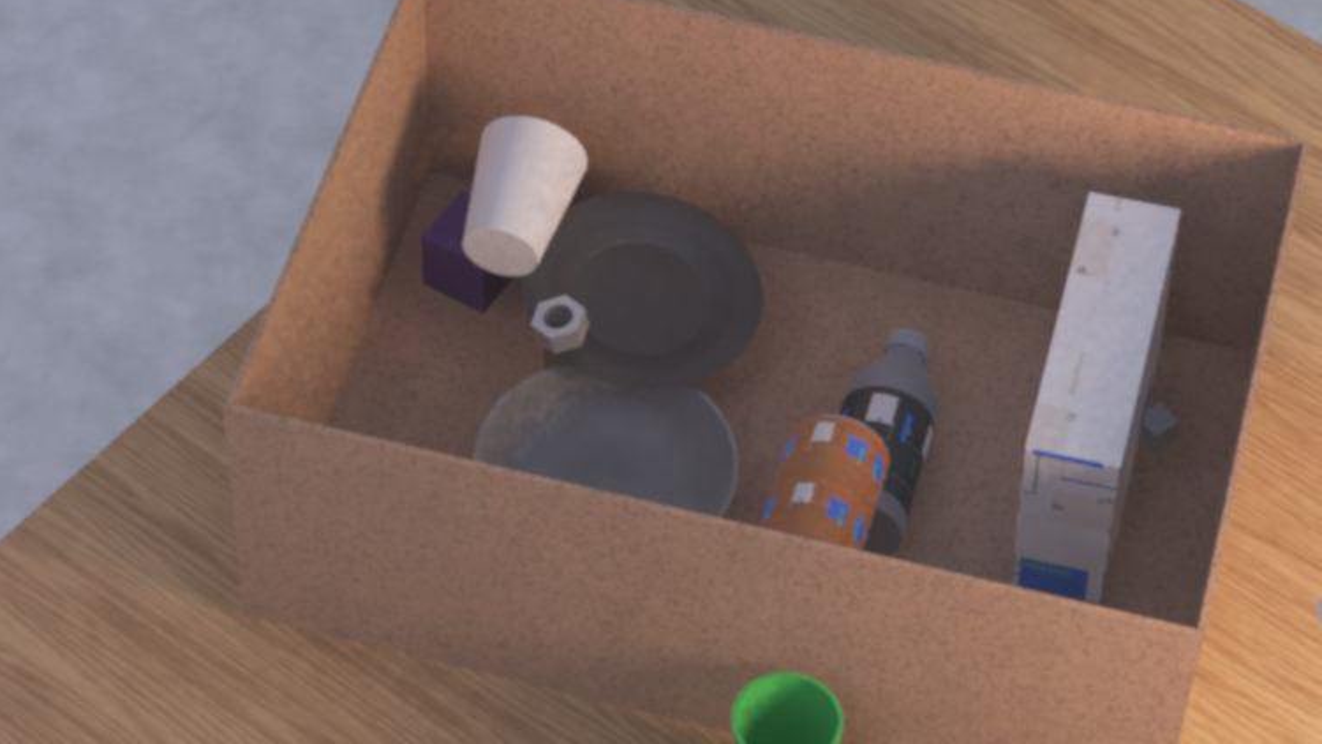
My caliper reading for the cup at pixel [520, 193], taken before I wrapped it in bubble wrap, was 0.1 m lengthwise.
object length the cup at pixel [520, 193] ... 0.1 m
